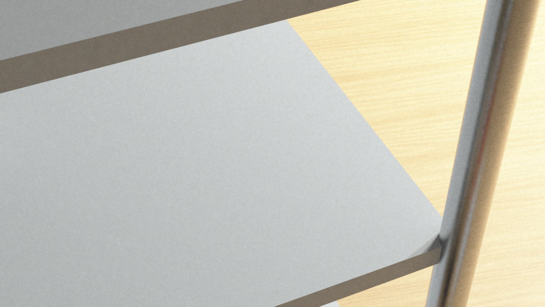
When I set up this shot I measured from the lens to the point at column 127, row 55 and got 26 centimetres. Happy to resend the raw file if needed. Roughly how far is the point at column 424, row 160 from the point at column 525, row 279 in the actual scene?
I get 14 centimetres.
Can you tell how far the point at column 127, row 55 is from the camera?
Depth: 26 centimetres.
